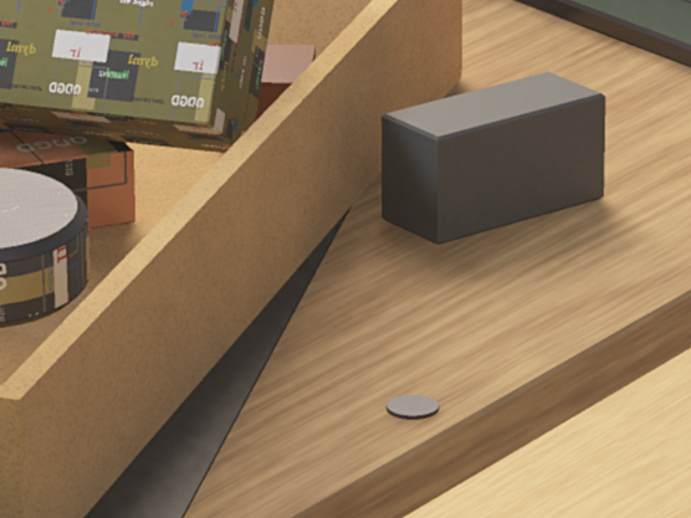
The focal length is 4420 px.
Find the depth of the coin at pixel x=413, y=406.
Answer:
1.8 meters.
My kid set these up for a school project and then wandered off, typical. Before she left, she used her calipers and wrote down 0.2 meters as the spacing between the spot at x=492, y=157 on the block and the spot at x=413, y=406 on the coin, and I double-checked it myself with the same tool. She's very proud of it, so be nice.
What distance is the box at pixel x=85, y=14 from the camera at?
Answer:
1.84 meters.
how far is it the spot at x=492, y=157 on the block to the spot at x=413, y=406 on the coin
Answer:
0.2 meters.
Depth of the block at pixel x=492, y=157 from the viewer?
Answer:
1.89 meters.
